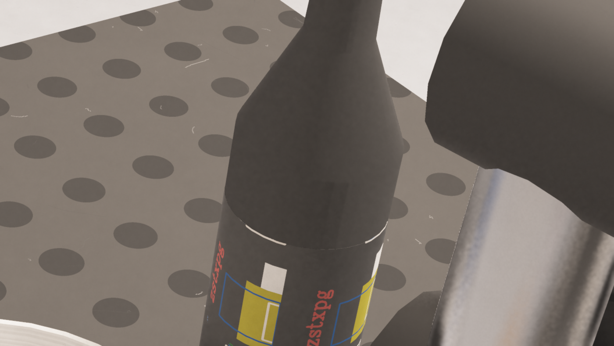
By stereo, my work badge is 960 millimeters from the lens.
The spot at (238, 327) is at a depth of 801 millimeters.
